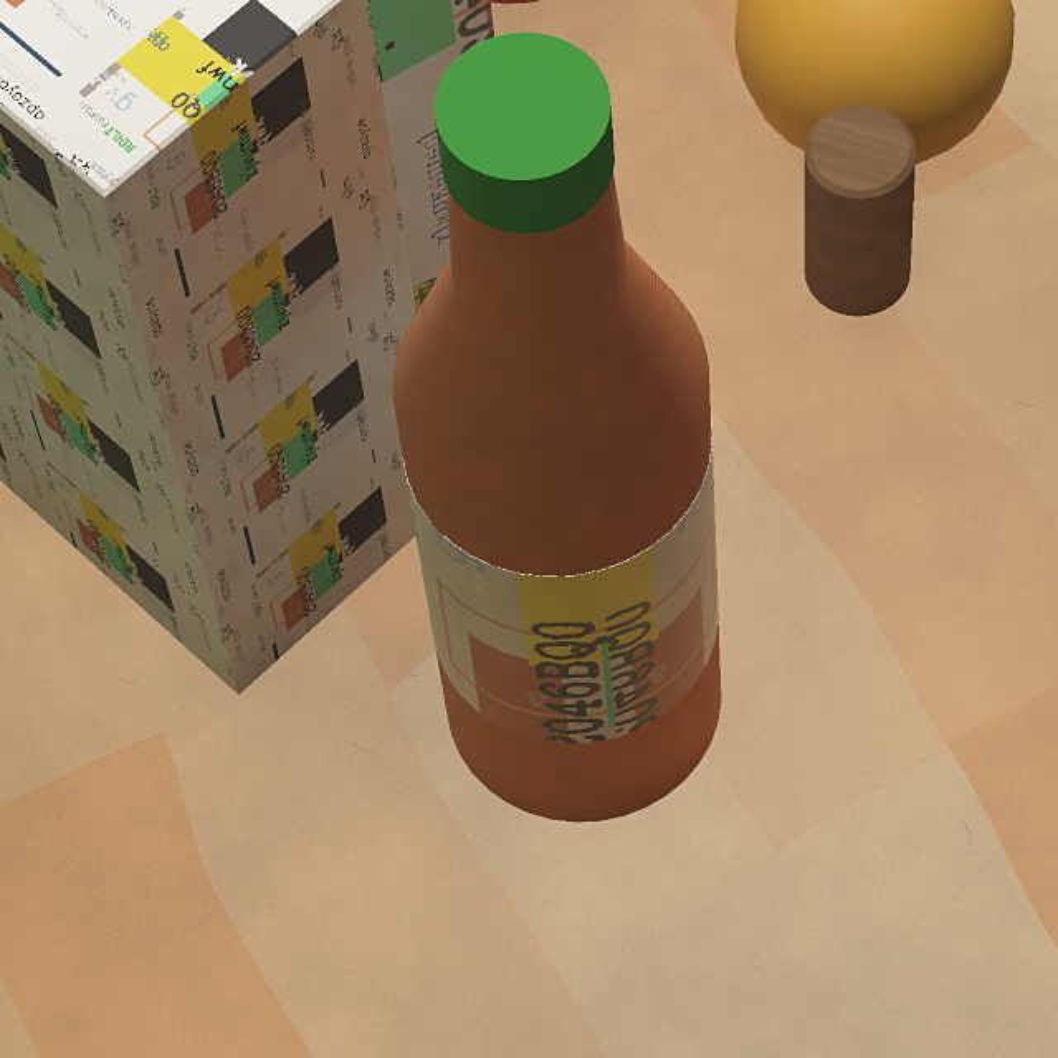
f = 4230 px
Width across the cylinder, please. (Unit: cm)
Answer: 2.3
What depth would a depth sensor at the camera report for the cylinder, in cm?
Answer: 92.4
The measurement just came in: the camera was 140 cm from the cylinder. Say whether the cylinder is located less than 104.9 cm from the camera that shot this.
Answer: no
